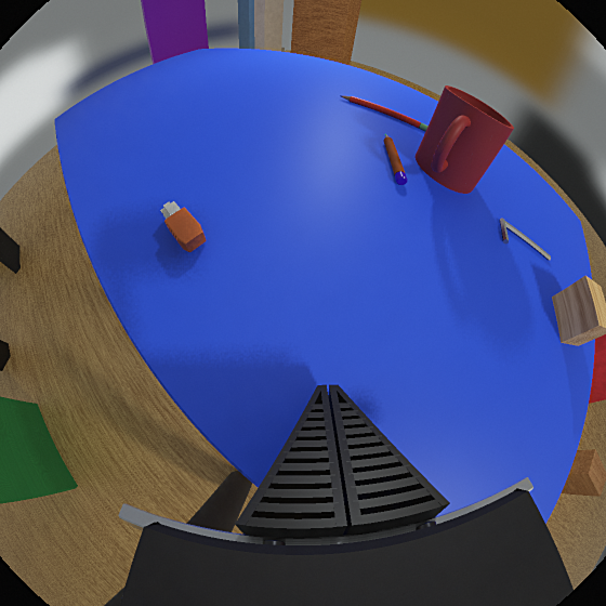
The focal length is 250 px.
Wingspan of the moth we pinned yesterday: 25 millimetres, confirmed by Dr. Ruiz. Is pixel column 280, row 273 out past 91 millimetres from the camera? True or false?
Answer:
True.
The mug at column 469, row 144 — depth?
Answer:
Somewhere near 141 millimetres.
